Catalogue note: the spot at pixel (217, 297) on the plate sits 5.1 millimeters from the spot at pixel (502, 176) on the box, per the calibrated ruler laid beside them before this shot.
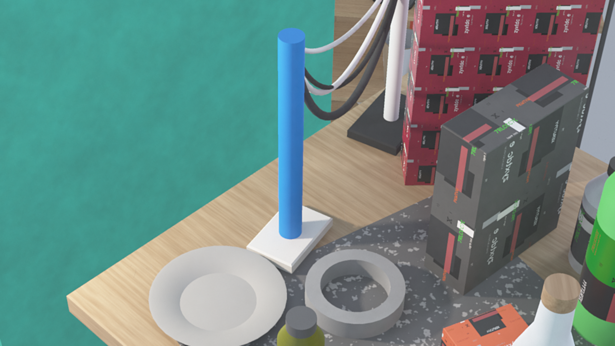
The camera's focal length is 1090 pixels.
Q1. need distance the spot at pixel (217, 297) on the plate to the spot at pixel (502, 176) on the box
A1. I think there's been a mix-up: it looks like 333 millimeters, not 5.1 millimeters.

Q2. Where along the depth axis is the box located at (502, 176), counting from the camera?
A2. 1108 millimeters.

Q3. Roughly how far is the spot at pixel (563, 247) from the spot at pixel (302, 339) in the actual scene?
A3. 379 millimeters.

